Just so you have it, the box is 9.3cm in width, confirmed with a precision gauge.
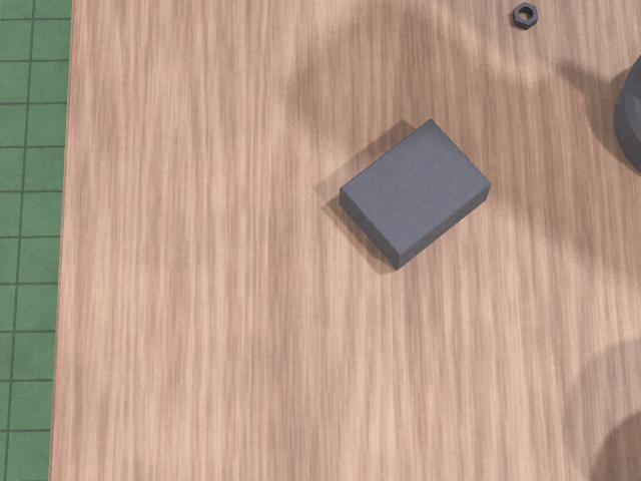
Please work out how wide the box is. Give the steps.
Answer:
Physical size ≈ 9.3 cm (given)
Answer: 9.3 cm
